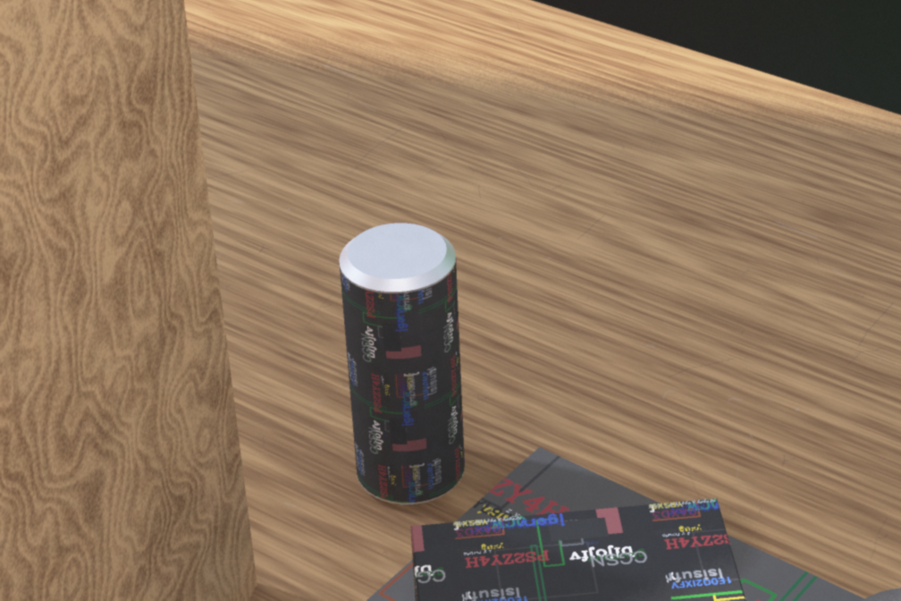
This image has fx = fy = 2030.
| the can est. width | 52 mm |
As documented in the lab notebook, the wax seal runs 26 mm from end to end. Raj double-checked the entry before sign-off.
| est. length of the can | 139 mm |
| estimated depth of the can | 929 mm |
